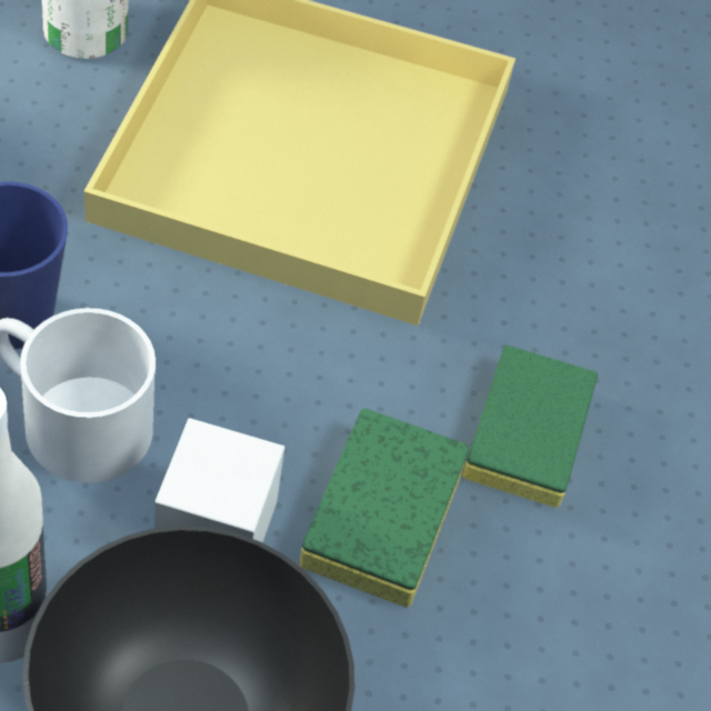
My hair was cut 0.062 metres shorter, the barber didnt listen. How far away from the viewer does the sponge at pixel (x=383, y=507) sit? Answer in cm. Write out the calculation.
Physical size ≈ 7.5 cm
Edge pixels: (327, 484), (440, 528)
Apparent size = √((440 - 327)² + (528 - 484)²) = 121 px
Focal length ≈ 1770 px
Distance = focal length · physical size / apparent size = 1770 · 7.5 / 121 = 109.7 cm
